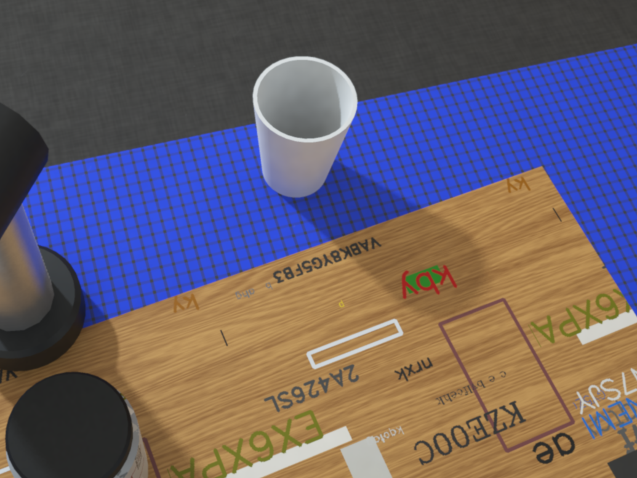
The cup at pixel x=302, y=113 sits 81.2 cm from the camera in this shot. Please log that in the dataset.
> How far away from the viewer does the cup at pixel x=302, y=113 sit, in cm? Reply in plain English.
81.2 cm.
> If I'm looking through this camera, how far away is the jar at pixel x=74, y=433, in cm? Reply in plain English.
58.2 cm from the camera.
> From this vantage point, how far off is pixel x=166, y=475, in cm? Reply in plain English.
It's 69.8 cm away.
